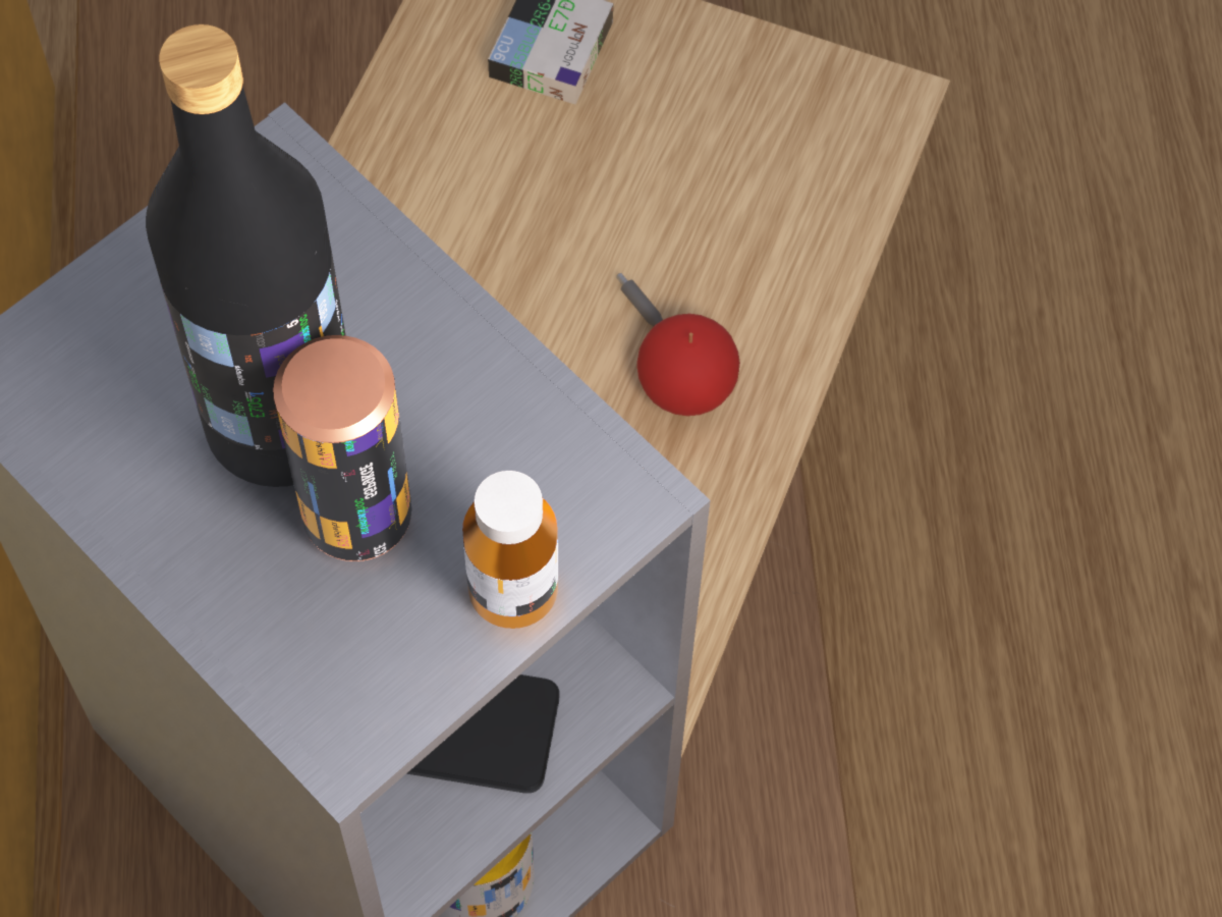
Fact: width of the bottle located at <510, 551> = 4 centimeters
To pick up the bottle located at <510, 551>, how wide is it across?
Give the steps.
Actual span = 4.0 cm (as stated)
Answer: 4.0 cm
